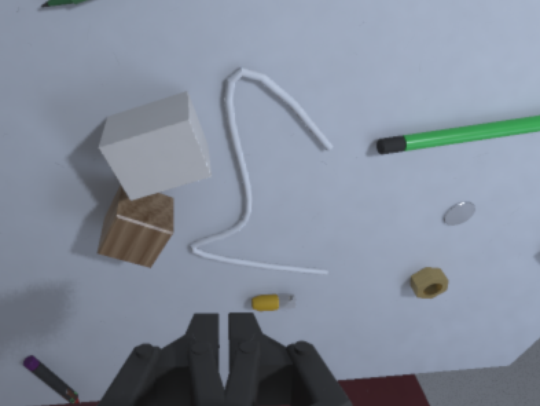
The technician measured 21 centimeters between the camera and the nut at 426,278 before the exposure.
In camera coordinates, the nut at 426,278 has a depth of 21 centimeters.
